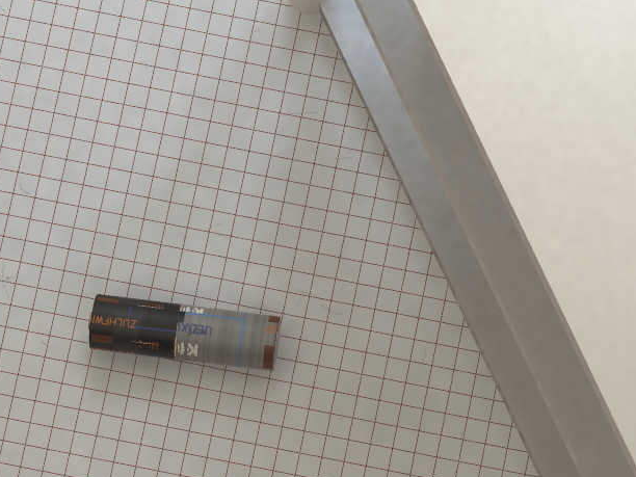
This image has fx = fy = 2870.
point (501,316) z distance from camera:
108 cm
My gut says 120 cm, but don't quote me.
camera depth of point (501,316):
108 cm
